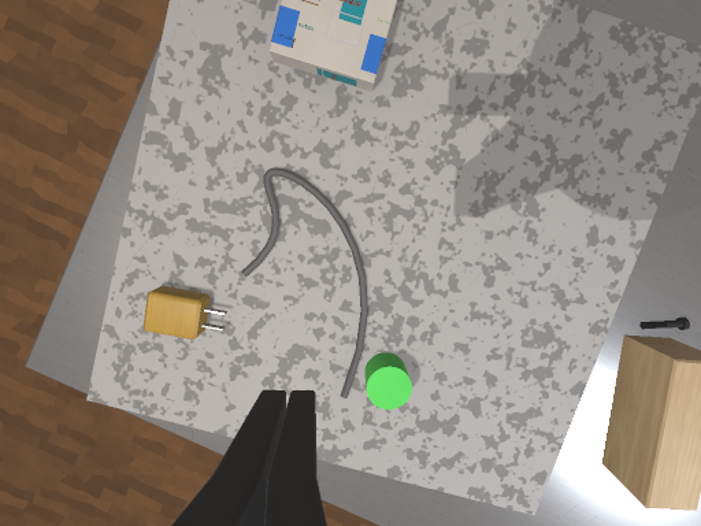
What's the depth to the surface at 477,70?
303mm
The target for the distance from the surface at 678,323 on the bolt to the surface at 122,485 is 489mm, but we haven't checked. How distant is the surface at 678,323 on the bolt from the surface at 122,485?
1366mm
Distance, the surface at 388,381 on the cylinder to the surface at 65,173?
1085mm
